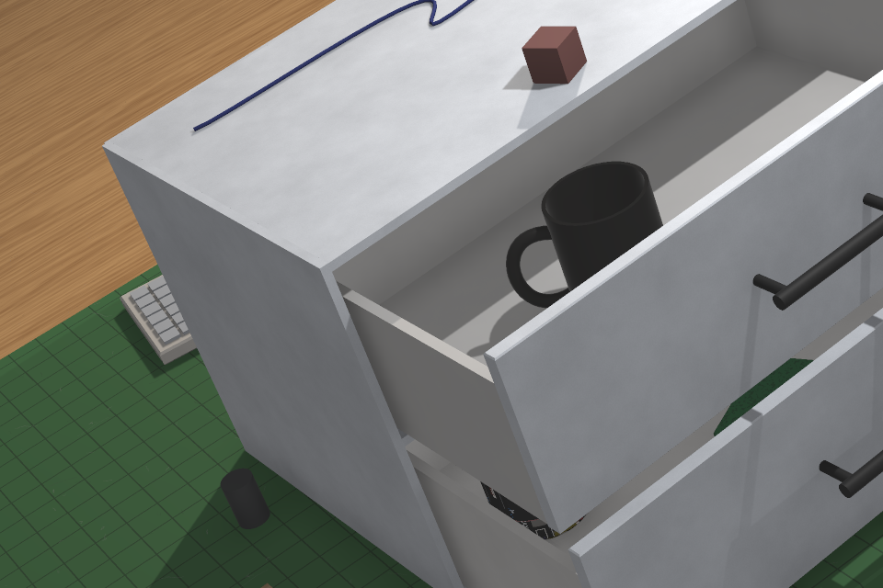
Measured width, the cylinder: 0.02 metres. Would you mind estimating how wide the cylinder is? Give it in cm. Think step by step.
True size ≈ 2.0 cm (given)
No estimate is needed, so the answer is 2.0 cm.
